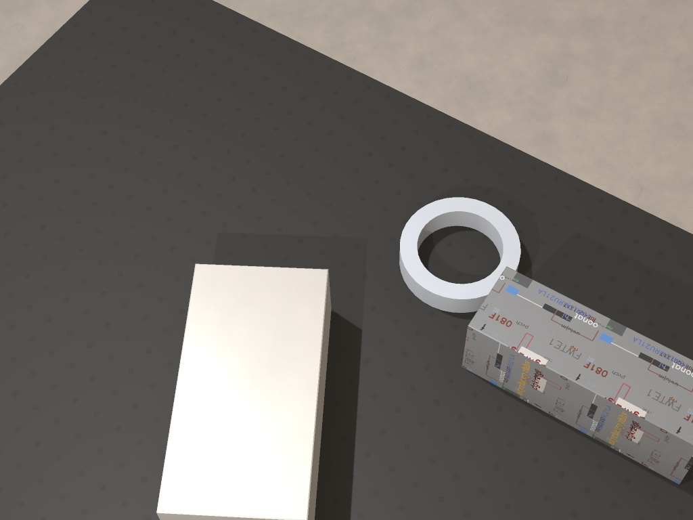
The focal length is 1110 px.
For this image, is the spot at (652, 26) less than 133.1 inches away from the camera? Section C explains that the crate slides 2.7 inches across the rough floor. yep
